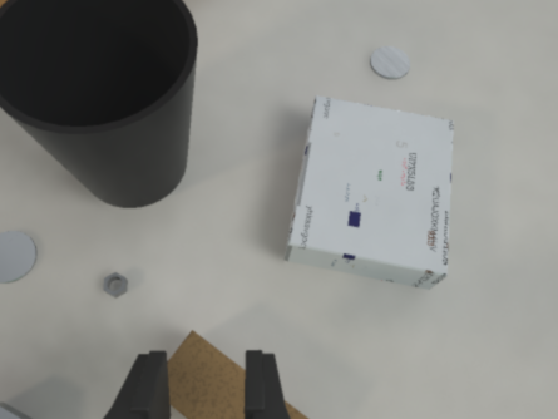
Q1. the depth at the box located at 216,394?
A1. About 19 centimetres.

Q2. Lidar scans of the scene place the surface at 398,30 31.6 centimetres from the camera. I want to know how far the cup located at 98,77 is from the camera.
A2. About 24.1 centimetres.

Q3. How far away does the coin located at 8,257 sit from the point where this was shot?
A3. About 23.4 centimetres.

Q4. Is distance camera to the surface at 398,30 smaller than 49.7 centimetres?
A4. Yes.

